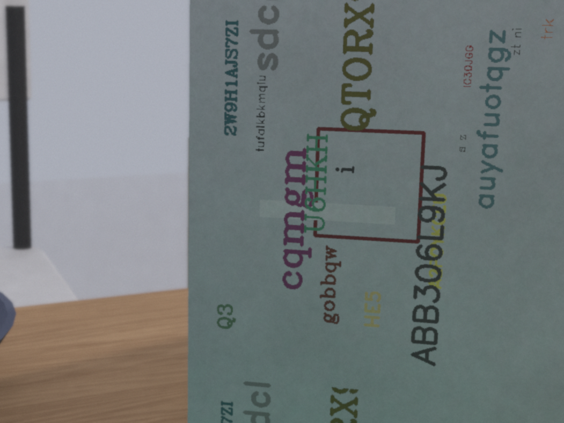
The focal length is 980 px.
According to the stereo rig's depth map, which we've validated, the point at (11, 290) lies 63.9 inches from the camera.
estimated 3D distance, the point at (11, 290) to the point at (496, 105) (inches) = 56.4
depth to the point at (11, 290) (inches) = 63.9
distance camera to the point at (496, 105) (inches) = 11.7
